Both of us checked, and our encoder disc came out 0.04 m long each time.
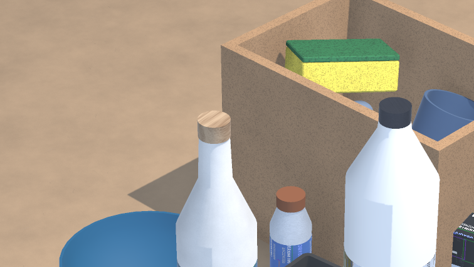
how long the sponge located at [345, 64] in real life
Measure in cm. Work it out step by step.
Distance from the camera ≈ 205.5 cm
Endpoints: (284, 67), (399, 65)
Apparent span = √((399 - 284)² + (67 - 65)²) = 115 px
Focal length ≈ 1930 px
Real span = distance from the camera · apparent span / focal length = 205.5 · 115 / 1930 = 12.2 cm
